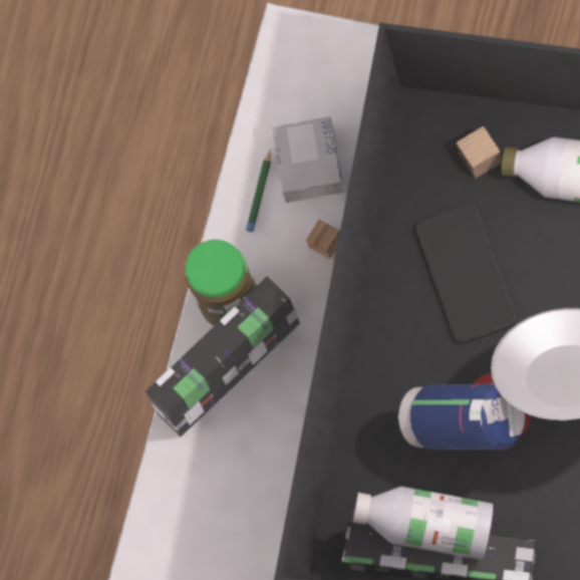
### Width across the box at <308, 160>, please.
0.06 metres

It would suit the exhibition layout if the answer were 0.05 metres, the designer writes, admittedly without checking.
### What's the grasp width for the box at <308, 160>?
0.06 metres

